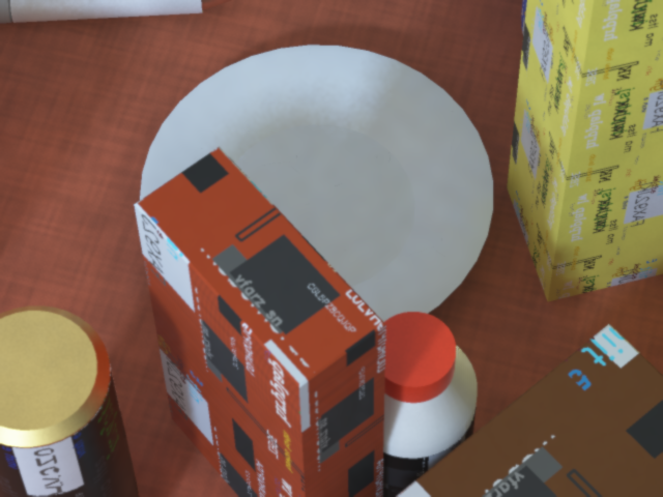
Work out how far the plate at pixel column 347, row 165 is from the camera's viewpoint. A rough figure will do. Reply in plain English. I'd say 94cm.
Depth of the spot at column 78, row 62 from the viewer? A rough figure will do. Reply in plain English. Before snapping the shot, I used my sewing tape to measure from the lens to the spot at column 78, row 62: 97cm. The stated value is 97cm.
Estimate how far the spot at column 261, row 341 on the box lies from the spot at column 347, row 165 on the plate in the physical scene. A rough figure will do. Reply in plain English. I get 24cm.
